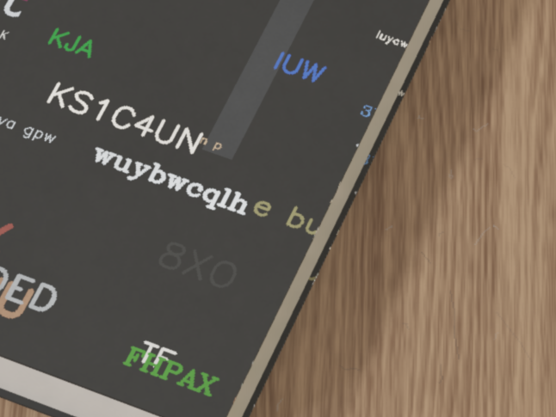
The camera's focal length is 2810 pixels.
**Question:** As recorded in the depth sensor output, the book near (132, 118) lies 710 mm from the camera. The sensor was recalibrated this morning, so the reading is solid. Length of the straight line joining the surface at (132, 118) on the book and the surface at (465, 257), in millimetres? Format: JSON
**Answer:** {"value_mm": 92}

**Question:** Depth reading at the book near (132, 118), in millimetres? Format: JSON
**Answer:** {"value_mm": 710}

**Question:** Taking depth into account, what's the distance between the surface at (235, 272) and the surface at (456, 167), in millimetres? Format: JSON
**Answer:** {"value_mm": 76}

